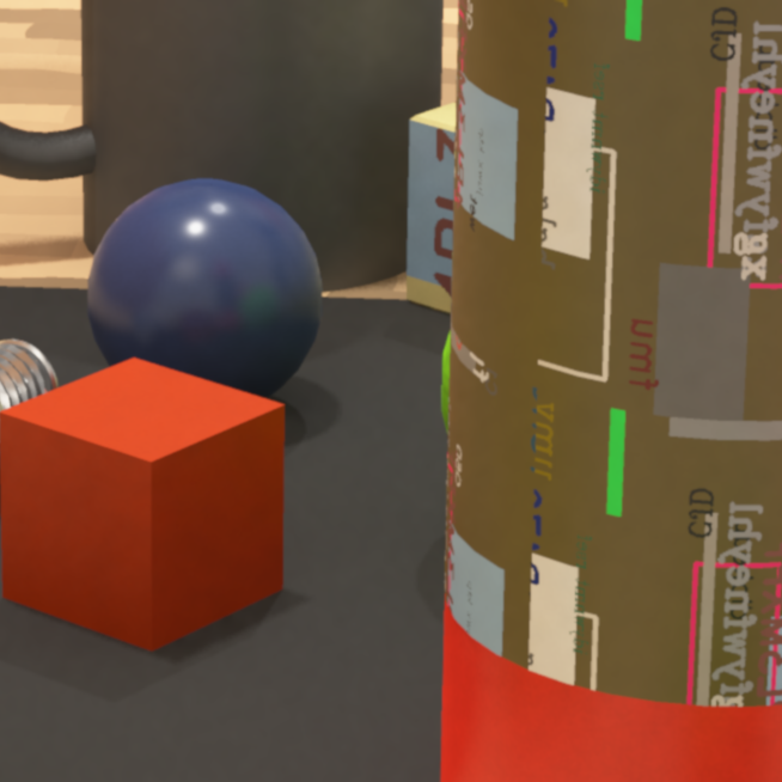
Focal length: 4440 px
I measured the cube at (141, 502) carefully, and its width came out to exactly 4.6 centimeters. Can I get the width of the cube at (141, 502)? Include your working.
Physical size ≈ 4.6 cm (as stated)
No estimate is needed, so the answer is 4.6 cm.
